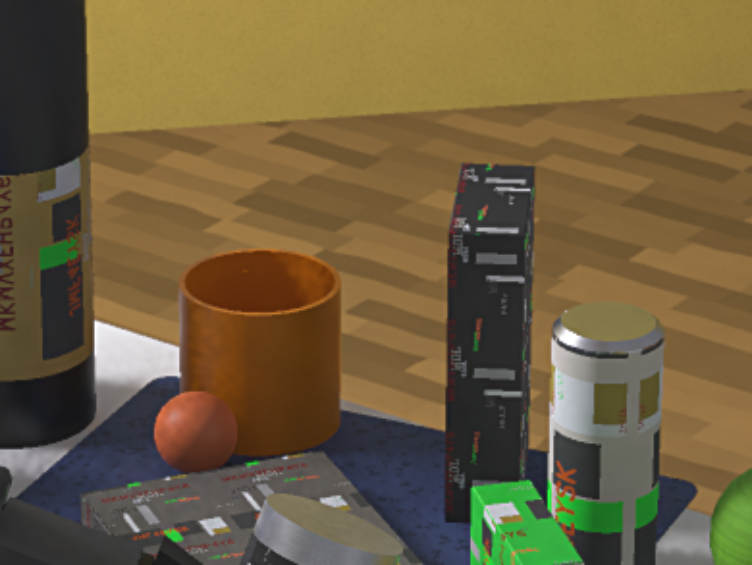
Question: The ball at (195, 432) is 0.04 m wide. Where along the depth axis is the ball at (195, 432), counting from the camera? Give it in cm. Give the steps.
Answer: True span ≈ 4.0 cm, as given
Edges: (155, 432), (236, 432)
Span in pixels = 236 - 155 = 81 px
Focal length ≈ 4030 px
Distance from the camera = focal length * true span / span in pixels = 4030 * 4.0 / 81 = 199.0 cm
